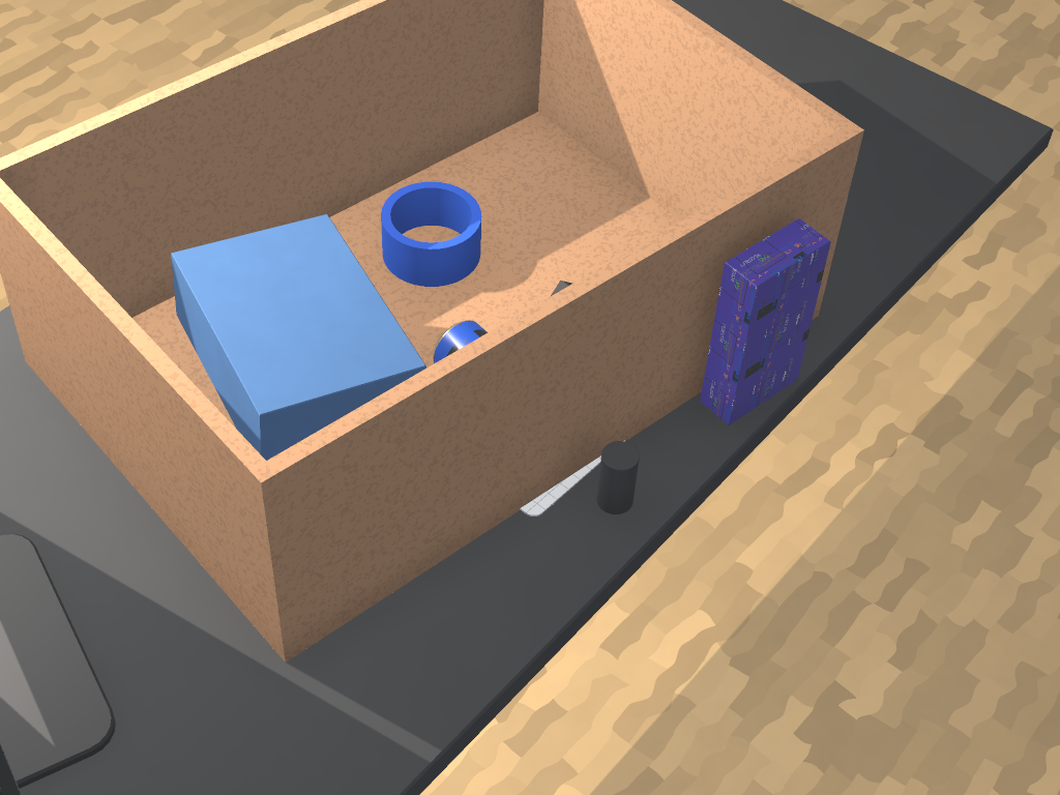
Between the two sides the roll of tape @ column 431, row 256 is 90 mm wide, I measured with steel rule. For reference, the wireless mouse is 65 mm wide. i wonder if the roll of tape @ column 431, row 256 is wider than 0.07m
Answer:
yes
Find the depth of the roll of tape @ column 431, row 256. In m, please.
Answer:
1.47m
